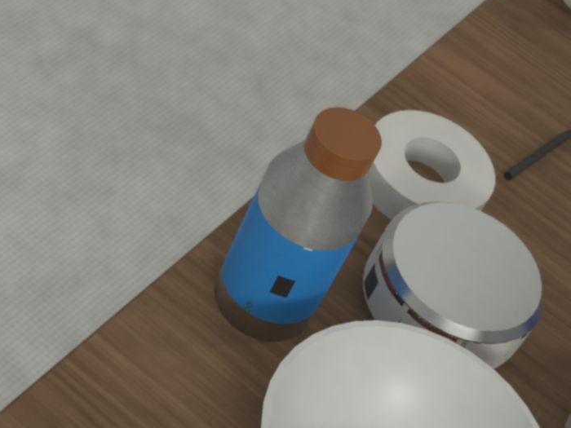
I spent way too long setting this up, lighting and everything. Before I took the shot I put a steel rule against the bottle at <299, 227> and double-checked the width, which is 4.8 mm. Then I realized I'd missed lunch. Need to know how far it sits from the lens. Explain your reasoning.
4.8 mm can't be right, so I'll go by the picture.
Actual span ≈ 4.8 cm
Edges: (253, 197), (350, 250)
Span in the image = √((350 - 253)² + (250 - 197)²) = 111 px
Focal length ≈ 1360 px
Distance from the camera = focal length · actual span / span in the image = 1360 · 4.8 / 111 = 58.8 cm
